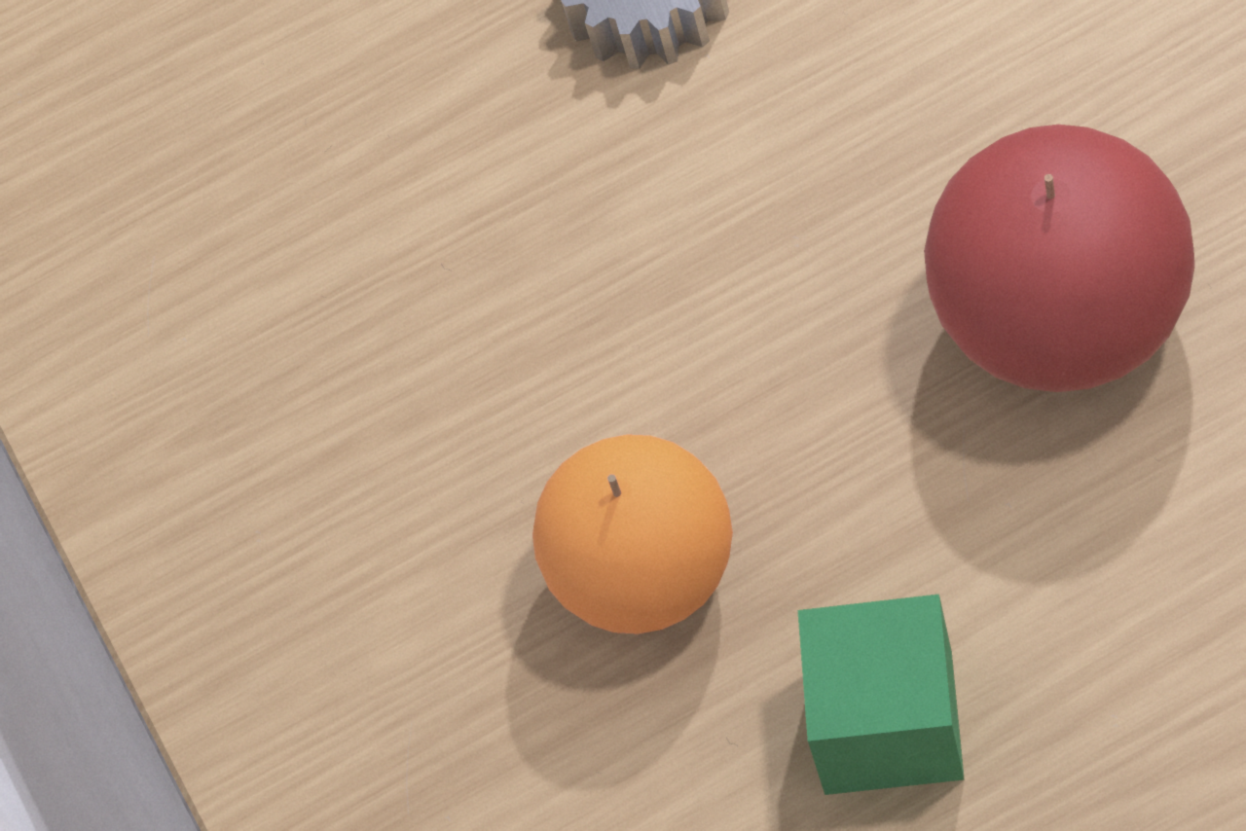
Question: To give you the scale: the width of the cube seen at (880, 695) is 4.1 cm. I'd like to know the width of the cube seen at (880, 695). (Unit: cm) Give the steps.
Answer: Actual span = 4.1 cm (your figure)
There's nothing to calculate: the width is 4.1 cm.
